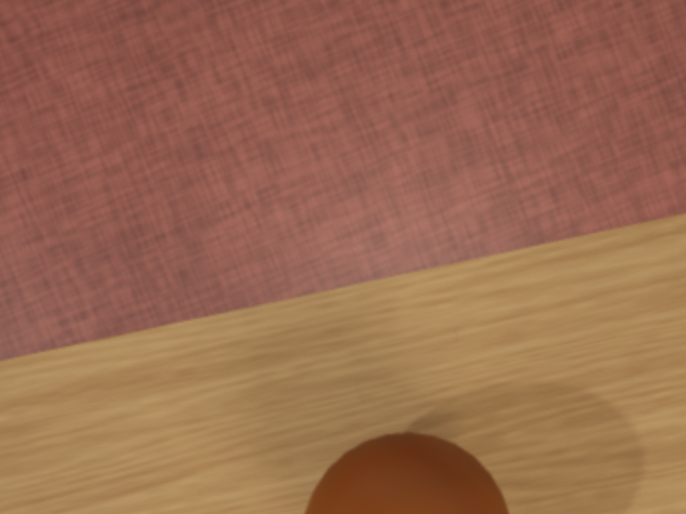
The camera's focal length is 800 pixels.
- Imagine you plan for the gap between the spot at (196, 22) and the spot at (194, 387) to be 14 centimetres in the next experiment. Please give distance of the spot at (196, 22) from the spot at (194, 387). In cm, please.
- around 12.9 centimetres
